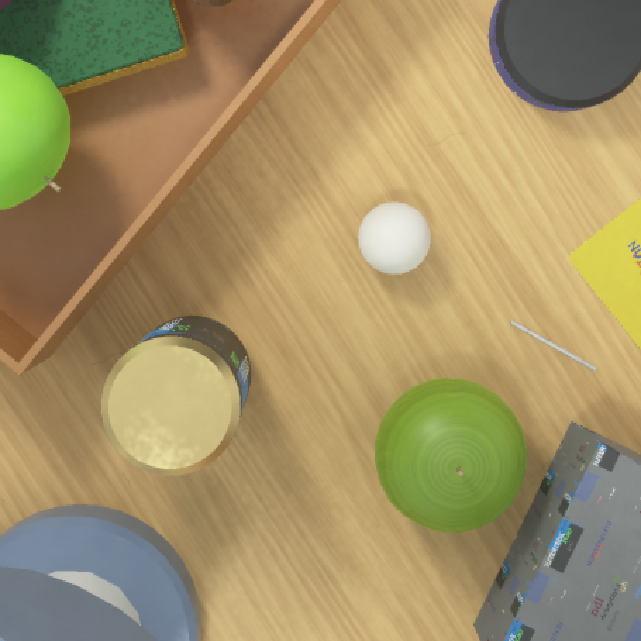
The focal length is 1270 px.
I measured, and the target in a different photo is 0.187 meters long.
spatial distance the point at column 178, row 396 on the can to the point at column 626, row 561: 0.247 meters
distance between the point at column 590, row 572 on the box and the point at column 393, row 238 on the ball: 0.199 meters
